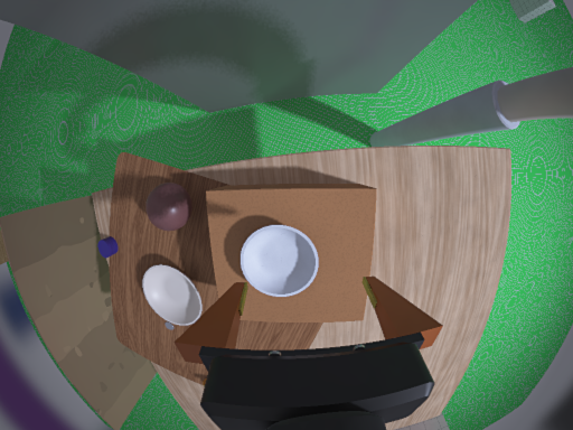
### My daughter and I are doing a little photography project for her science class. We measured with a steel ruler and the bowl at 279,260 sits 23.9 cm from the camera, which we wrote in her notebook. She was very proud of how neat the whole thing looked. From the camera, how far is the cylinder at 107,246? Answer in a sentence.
The camera sees the cylinder at 107,246 at a depth of 31.8 cm.

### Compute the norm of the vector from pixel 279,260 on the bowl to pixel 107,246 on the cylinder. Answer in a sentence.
The 3D distance between pixel 279,260 on the bowl and pixel 107,246 on the cylinder comes to 32.3 cm.

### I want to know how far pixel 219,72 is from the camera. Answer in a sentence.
The range from the camera to pixel 219,72 is 58.7 cm.

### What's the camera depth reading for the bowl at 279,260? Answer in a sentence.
The z-distance from the camera to the bowl at 279,260 is 23.9 cm.

